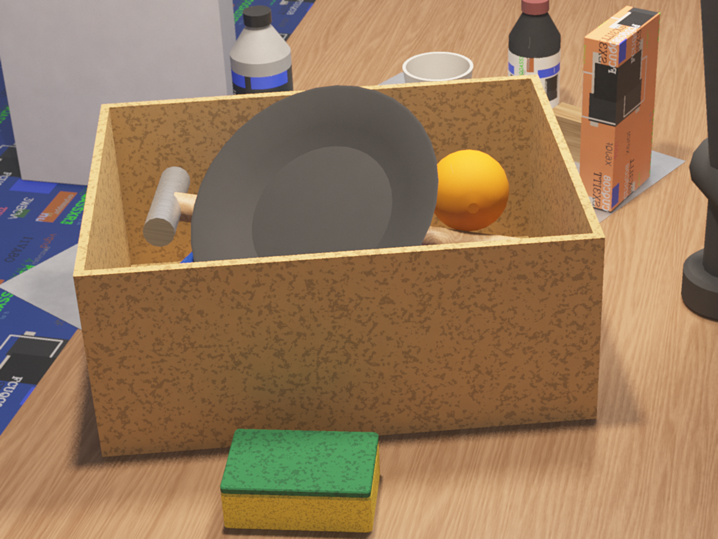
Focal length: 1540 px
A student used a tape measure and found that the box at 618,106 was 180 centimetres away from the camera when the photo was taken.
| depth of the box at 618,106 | 180 centimetres |
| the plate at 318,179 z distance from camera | 159.6 centimetres |
